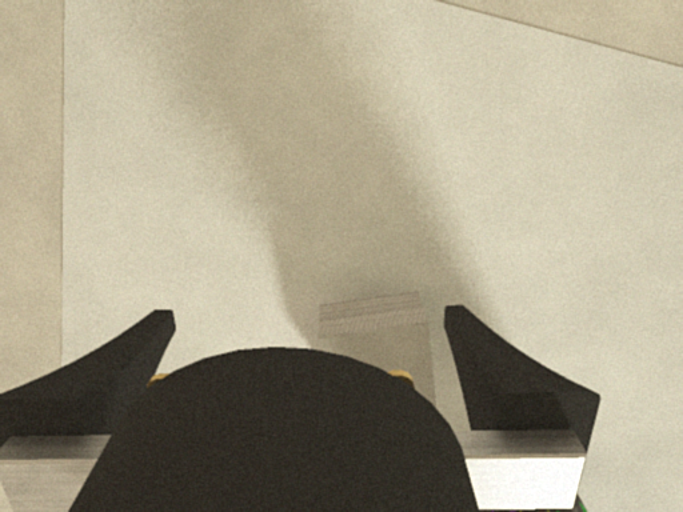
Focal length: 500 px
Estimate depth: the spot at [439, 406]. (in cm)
21.3

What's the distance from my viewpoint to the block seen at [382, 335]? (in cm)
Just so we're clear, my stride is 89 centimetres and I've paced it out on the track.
17

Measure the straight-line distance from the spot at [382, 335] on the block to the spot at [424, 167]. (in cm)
5.9

